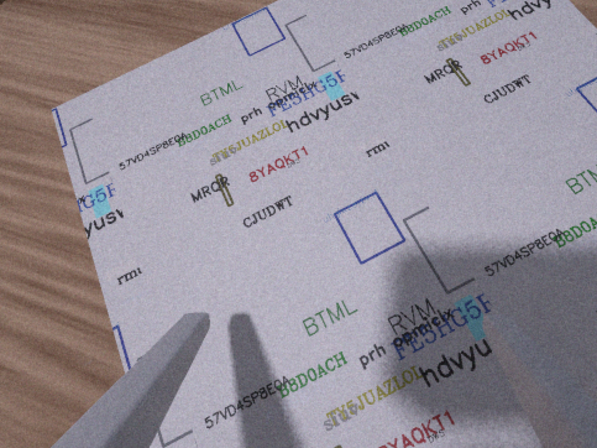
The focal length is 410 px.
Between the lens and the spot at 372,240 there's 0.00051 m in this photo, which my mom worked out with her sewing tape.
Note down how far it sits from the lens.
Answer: About 0.138 m, going by the photo. Is 0.00051 m a typo?
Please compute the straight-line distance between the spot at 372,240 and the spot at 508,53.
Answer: 0.092 m
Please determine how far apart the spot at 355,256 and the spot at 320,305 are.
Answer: 0.02 m
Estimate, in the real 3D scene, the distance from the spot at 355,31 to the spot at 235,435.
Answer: 0.155 m
